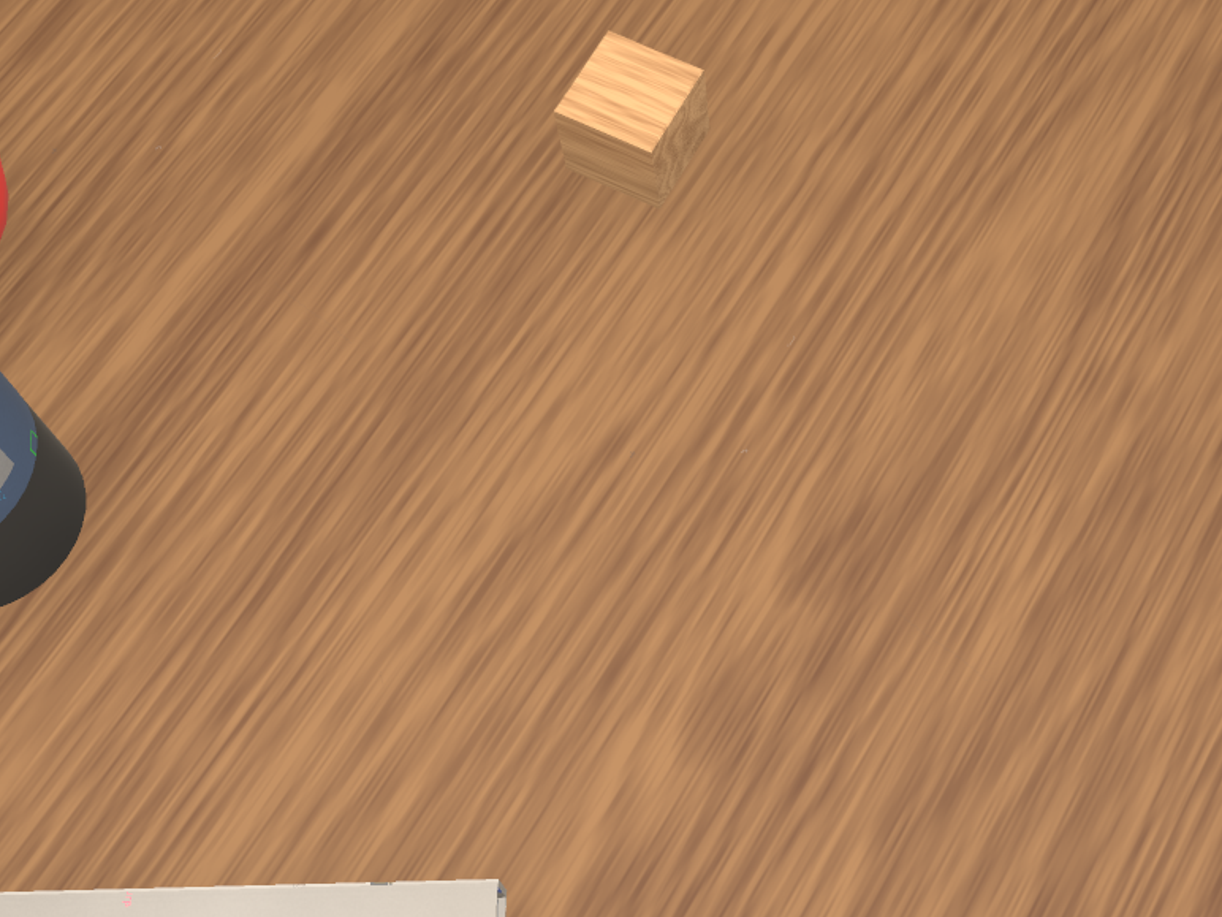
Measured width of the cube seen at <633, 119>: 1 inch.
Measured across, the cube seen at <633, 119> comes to 1 inch.
